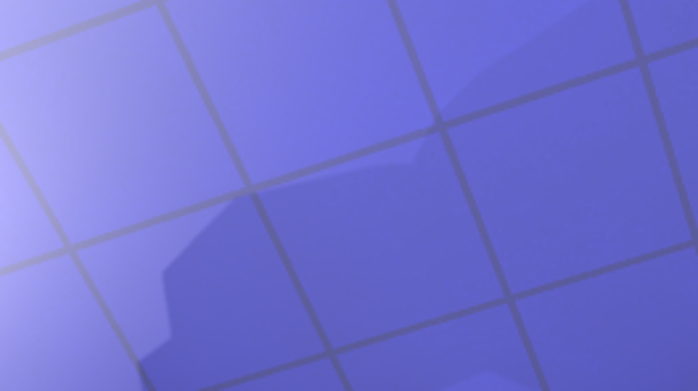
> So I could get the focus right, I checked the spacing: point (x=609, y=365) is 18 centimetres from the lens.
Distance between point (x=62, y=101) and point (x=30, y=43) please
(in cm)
0.9 centimetres
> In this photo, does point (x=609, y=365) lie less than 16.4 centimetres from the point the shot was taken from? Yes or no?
No
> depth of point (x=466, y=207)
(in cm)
17.2 centimetres
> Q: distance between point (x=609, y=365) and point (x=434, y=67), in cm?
5.9 centimetres
